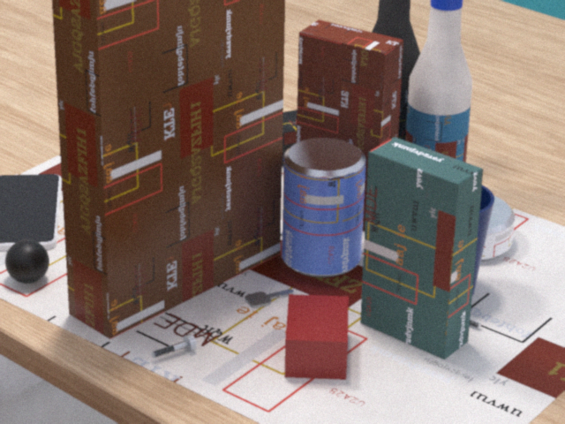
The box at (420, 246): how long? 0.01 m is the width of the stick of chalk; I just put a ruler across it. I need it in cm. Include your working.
Distance: about 135.6 cm
Opposite edges: (409, 343), (427, 148)
Apparent size = sqrt((427 - 409)^2 + (343 - 148)^2) = 196 px
Focal length: about 1610 px
Actual size = distance * apparent size / focal length = 135.6 * 196 / 1610 = 16.5 cm
